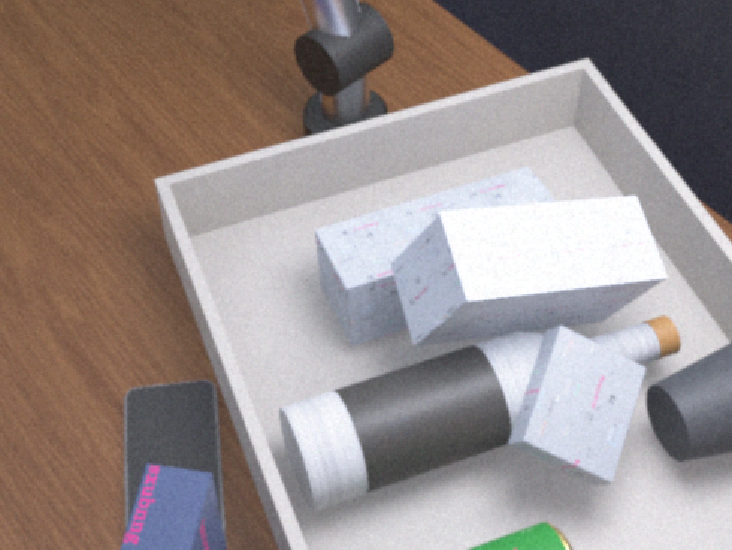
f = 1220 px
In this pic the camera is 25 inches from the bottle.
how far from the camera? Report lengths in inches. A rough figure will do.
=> 25
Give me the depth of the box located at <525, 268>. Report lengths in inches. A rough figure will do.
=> 25
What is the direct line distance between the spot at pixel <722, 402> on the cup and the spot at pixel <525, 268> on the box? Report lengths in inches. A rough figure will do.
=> 5
